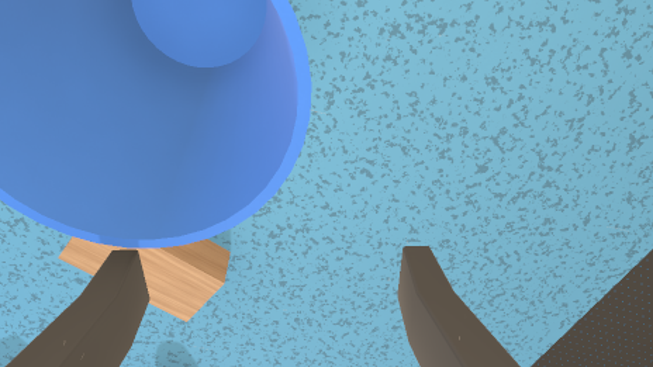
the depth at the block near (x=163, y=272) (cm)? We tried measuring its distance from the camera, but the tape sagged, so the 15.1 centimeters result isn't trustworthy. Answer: 23.3 centimetres, roughly.
